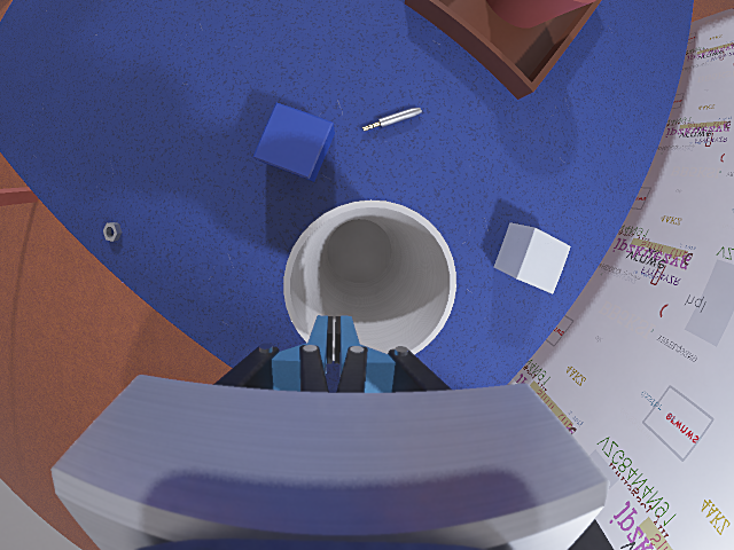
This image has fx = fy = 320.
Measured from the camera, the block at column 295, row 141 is 189 mm away.
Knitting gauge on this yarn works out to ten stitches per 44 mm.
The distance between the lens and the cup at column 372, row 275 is 252 mm.
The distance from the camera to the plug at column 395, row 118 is 221 mm.
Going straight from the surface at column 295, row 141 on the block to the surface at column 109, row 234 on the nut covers 199 mm.
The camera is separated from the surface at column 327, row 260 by 242 mm.
